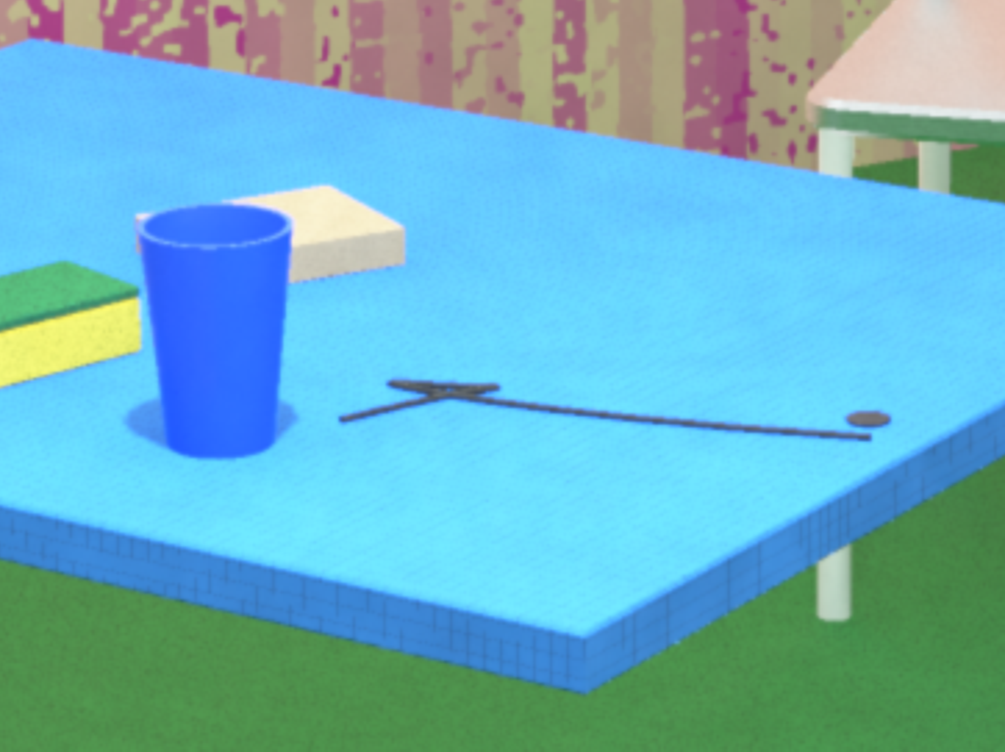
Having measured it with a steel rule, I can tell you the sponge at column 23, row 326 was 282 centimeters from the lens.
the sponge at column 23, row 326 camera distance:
282 centimeters.
